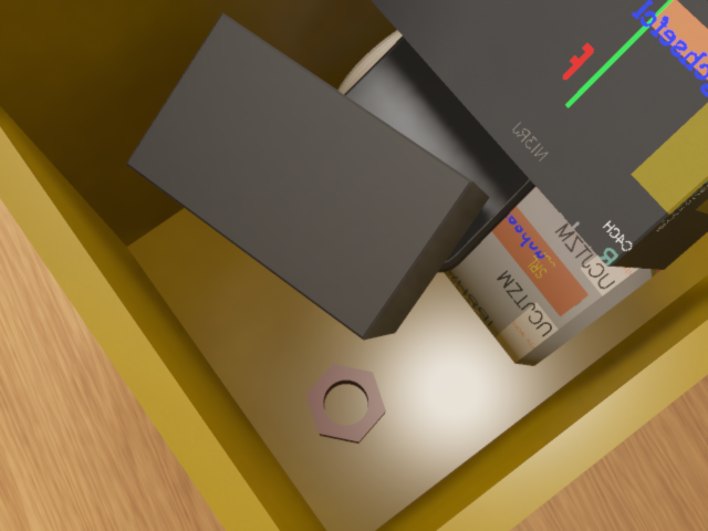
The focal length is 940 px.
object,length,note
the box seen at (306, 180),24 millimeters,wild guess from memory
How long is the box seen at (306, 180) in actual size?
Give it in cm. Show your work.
Distance ≈ 29.9 cm
Edges: (173, 92), (436, 273)
Apparent size = √((436 − 173)² + (273 − 92)²) = 319 px
Physical size = distance × apparent size / focal length = 29.9 × 319 / 940 = 10.1 cm
